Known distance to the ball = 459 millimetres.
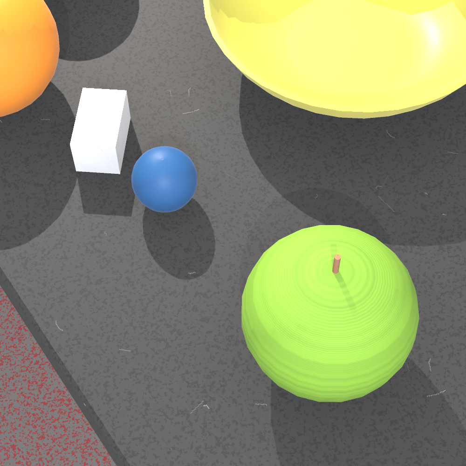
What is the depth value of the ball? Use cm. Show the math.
Depth ≈ 45.9 cm (given)
No estimate is needed, so the answer is 45.9 cm.
